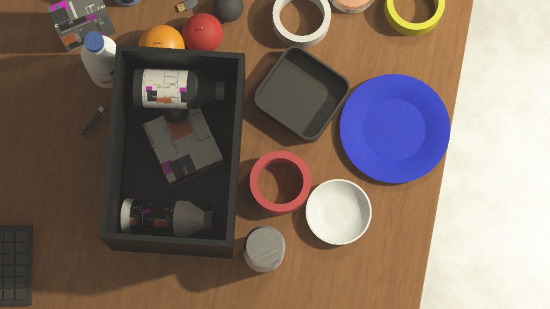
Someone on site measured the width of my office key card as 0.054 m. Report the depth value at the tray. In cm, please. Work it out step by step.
True span ≈ 13.2 cm
Opposite edges: (269, 71), (333, 116)
Apparent span = √((333 − 269)² + (116 − 71)²) = 78 px
Focal length ≈ 1550 px
Distance = focal length × true span ÷ apparent span = 1550 × 13.2 ÷ 78 = 262.3 cm
